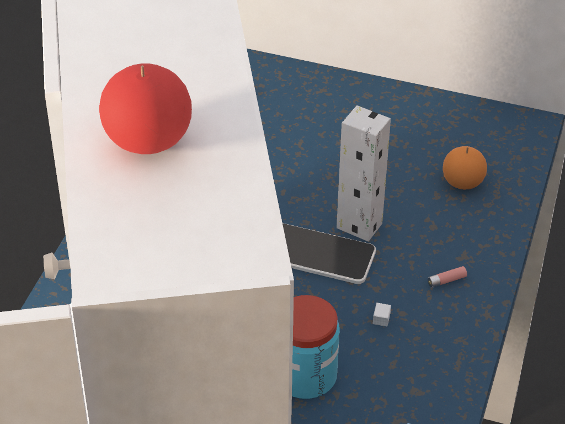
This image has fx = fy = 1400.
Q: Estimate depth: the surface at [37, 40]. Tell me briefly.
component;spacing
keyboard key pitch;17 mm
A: Roughly 3346 mm.
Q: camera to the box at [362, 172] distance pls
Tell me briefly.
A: I'd say 1764 mm.
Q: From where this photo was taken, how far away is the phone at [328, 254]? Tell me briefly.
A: Maybe 1814 mm.
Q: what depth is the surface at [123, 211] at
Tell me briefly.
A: Its depth is about 1151 mm.
